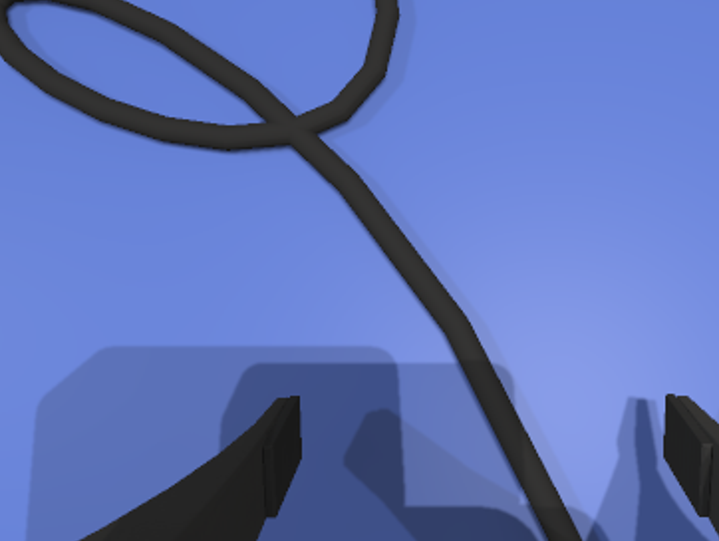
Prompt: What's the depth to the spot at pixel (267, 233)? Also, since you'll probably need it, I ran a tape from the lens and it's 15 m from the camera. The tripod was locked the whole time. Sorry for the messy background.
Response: That 15 m doesn't fit this picture. I'd estimate 15 centimetres.

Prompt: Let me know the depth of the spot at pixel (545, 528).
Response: 12.5 centimetres

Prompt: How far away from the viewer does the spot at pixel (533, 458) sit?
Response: 12.7 centimetres

